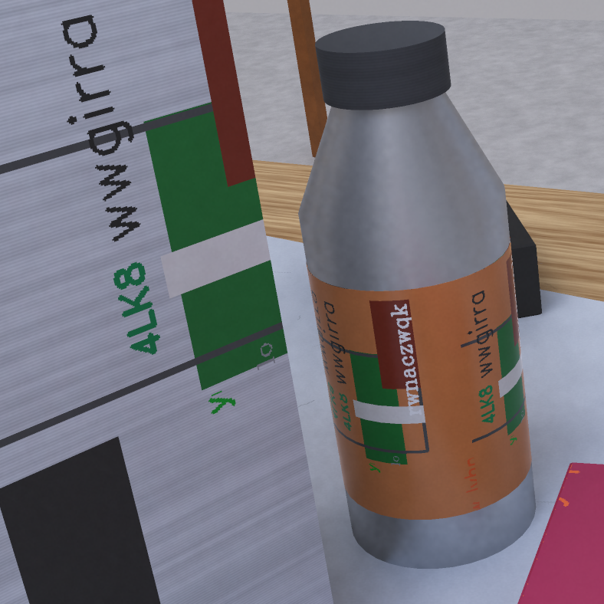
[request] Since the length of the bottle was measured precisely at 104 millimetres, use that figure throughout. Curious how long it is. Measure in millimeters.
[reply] 104 millimetres
